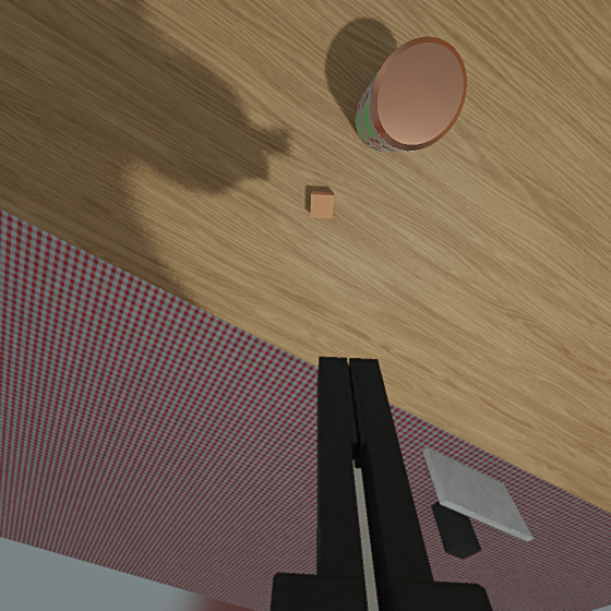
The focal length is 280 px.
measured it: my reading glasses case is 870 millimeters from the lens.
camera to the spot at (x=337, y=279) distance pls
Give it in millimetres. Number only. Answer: 398
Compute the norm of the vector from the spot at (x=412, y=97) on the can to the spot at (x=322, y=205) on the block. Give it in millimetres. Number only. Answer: 143
